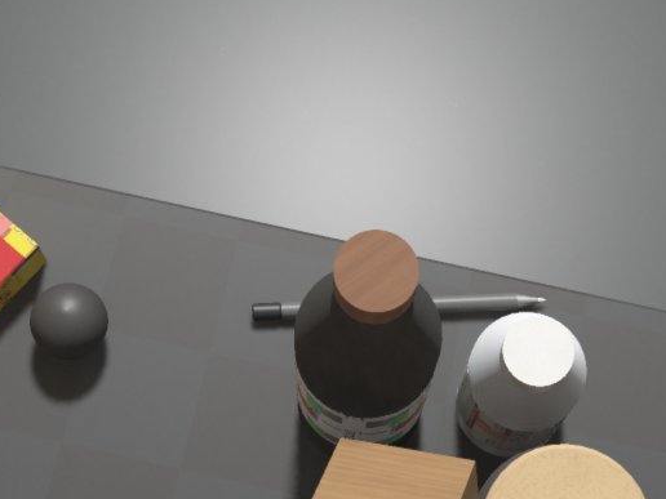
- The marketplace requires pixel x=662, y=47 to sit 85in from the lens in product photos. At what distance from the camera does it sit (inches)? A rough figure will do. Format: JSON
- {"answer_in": 69}
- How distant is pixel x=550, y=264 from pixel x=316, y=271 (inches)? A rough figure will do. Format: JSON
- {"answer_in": 36}
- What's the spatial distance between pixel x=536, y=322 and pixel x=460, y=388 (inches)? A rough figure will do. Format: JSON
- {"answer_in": 3}
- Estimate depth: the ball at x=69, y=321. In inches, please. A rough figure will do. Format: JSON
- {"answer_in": 30}
